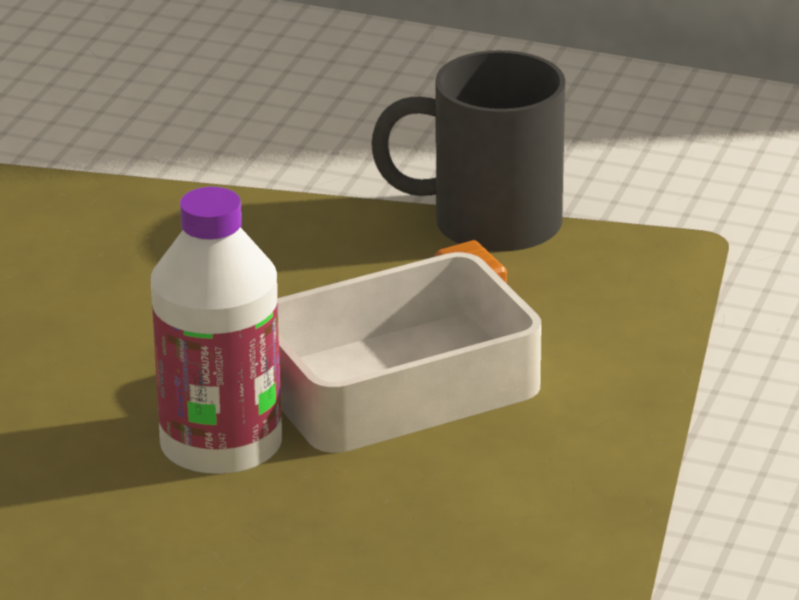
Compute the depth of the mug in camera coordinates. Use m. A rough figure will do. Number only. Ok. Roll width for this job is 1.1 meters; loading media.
1.8

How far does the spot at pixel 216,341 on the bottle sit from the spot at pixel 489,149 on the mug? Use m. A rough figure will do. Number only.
0.3

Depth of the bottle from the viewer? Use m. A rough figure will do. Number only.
1.6

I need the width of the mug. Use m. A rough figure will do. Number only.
0.1

